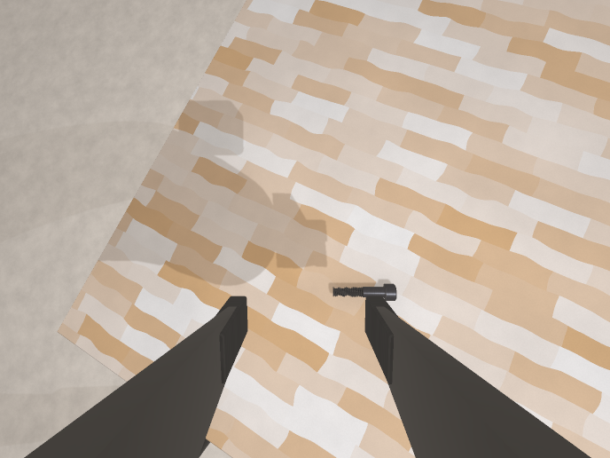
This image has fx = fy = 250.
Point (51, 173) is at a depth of 39in.
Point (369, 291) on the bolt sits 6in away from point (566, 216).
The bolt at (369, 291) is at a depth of 7in.
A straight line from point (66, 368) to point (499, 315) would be 48in long.
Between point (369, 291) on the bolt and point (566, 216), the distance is 6in.
